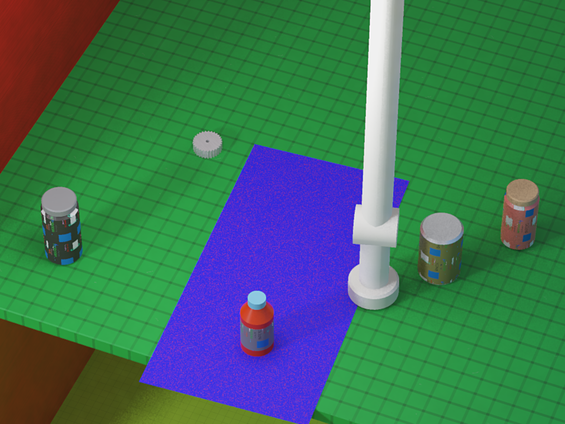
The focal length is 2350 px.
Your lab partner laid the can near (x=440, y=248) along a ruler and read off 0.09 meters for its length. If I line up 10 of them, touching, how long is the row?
0.9 meters
